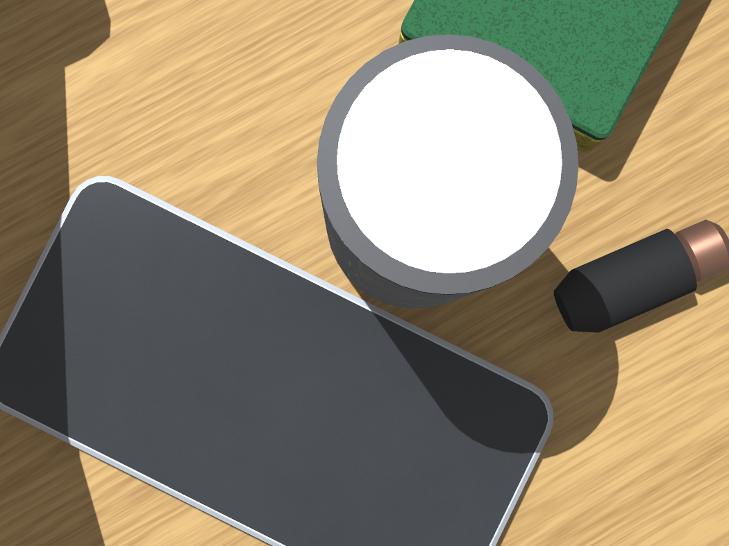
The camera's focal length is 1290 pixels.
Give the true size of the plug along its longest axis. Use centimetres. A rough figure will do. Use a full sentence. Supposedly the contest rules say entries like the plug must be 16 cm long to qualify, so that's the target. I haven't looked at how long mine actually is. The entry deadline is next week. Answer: The overall length of the plug works out to 5 cm.
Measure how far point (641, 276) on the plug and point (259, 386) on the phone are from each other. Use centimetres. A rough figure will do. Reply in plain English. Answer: Straight-line distance, point (641, 276) on the plug to point (259, 386) on the phone: 12 cm.
